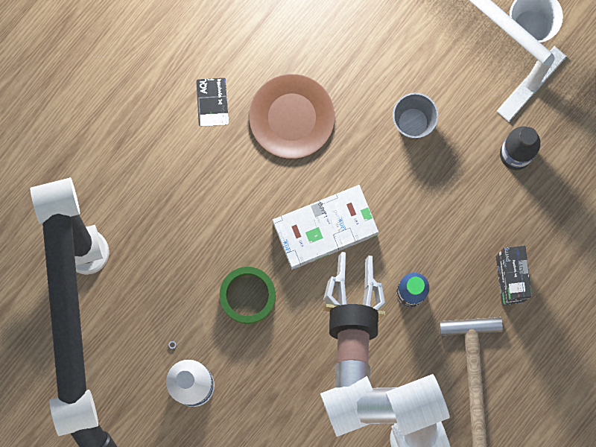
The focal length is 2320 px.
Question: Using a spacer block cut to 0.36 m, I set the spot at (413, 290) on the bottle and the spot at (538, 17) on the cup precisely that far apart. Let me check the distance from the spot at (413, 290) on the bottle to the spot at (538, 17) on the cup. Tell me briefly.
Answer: The answer is 0.36 m.

